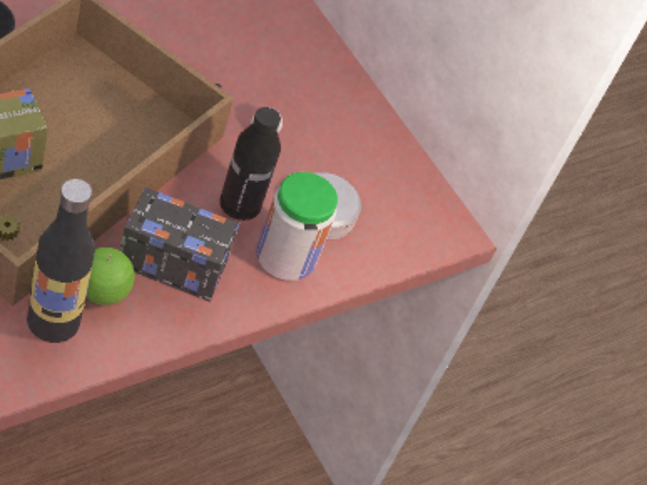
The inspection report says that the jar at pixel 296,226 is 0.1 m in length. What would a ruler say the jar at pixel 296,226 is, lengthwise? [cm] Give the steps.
True span = 10.0 cm, as given
No estimate is needed, so the answer is 10.0 cm.
